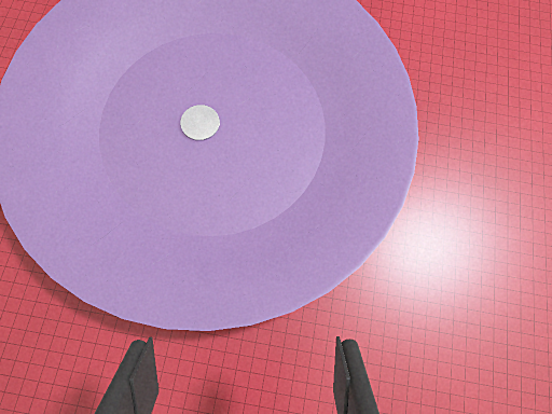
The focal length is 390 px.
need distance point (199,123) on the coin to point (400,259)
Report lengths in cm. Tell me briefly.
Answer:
roughly 15.6 centimetres
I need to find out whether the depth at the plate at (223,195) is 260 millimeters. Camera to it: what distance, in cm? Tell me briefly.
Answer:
Somewhere near 24.5 centimetres.
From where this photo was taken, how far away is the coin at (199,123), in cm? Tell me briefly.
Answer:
About 25.7 centimetres from the camera.
